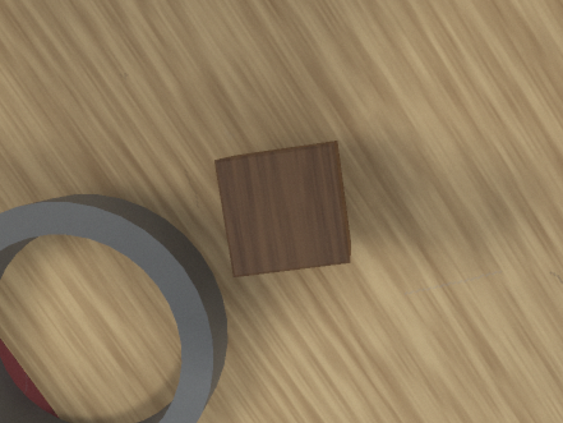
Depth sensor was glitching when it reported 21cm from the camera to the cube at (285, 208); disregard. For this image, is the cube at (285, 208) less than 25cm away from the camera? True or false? true
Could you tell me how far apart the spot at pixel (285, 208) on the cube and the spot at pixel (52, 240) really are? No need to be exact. 9cm
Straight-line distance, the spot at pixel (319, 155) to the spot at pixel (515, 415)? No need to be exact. 12cm
